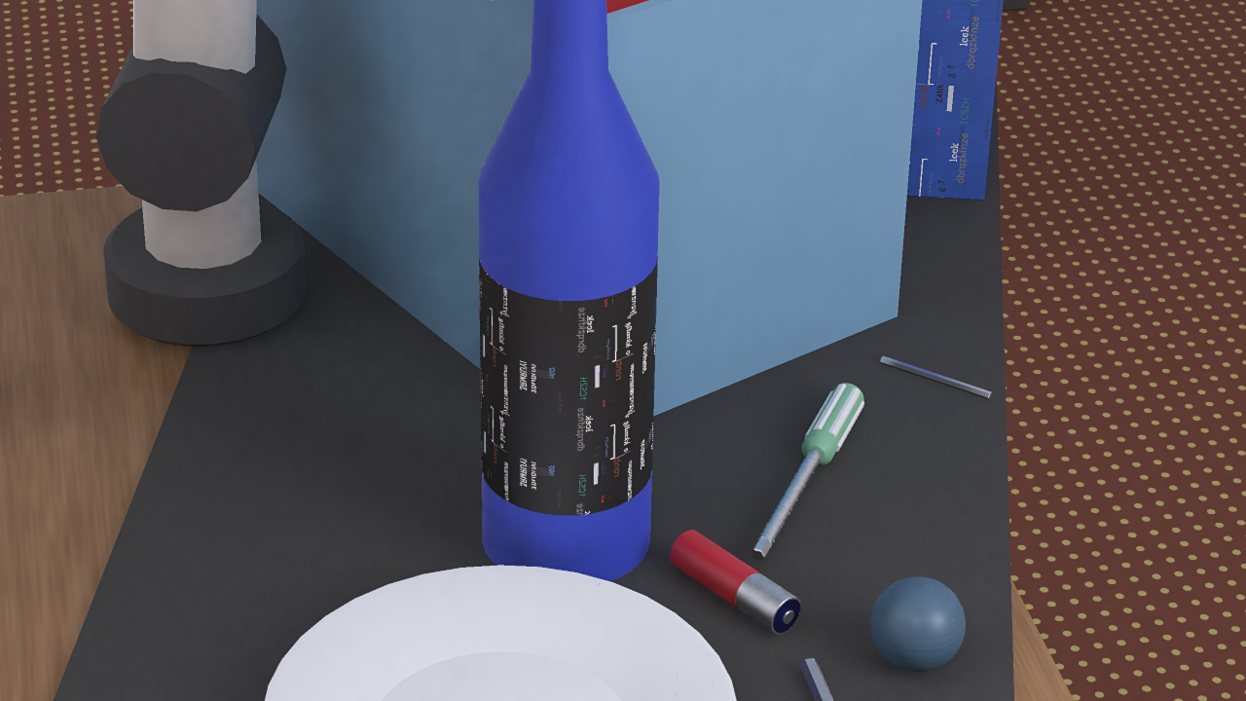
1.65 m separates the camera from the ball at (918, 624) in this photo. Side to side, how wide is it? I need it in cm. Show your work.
Depth ≈ 165.0 cm, as given
Opposite edges: (884, 590), (951, 657)
Size in the image = √((951 - 884)² + (657 - 590)²) = 95 px
Focal length ≈ 2980 px
Physical size = depth · size in the image / focal length = 165.0 · 95 / 2980 = 5.3 cm
